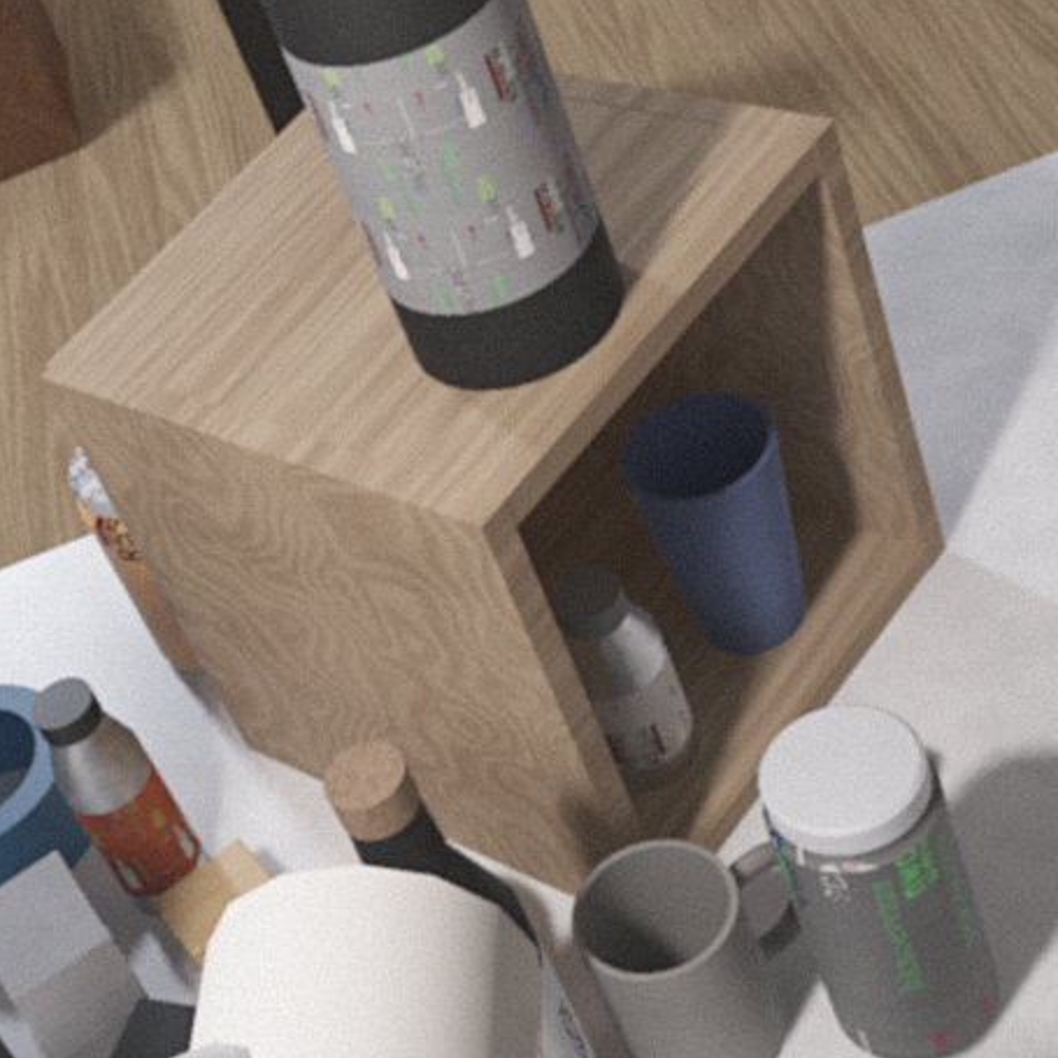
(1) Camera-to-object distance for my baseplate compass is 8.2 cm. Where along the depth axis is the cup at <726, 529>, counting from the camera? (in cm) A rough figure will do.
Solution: 106 cm.
